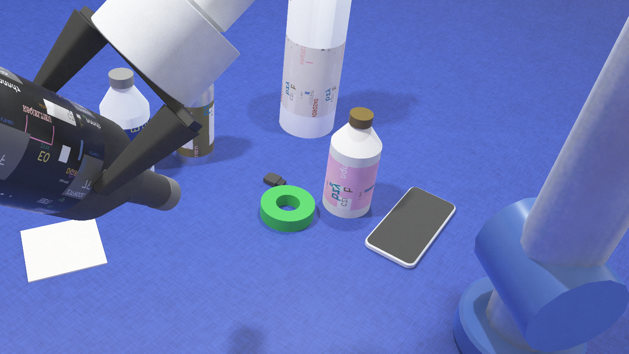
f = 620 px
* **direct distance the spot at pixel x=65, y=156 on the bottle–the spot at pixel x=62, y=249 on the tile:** 0.414 meters
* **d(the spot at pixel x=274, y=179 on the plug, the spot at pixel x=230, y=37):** 0.444 meters
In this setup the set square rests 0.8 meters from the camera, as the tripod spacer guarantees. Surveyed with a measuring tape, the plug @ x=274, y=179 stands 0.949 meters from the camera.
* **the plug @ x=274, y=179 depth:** 0.949 meters
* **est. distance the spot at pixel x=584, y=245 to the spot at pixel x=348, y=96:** 0.645 meters
